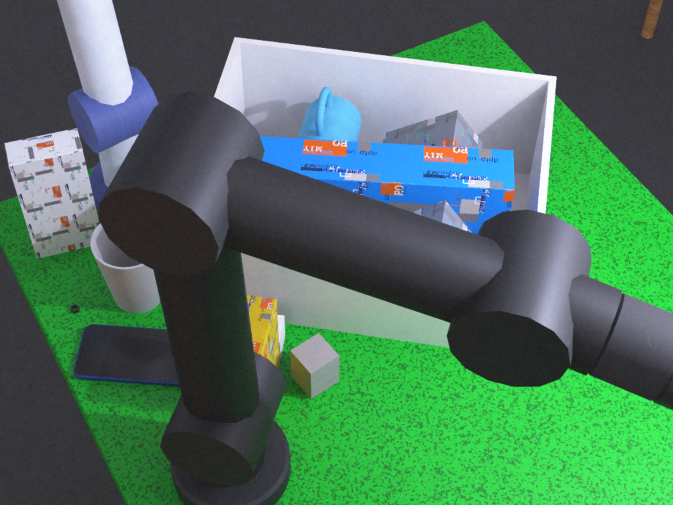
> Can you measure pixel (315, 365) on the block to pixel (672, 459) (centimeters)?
40.5 cm
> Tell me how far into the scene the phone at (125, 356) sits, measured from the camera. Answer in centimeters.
134.9 cm
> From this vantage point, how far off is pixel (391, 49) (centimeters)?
272.3 cm
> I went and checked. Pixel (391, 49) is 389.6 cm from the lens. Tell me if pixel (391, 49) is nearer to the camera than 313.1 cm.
no
